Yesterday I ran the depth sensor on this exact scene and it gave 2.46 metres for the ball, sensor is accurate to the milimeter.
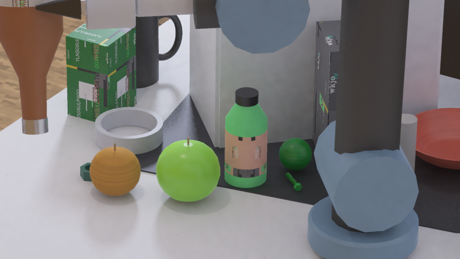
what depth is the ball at 2.46 metres
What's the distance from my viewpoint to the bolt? 2.45 metres
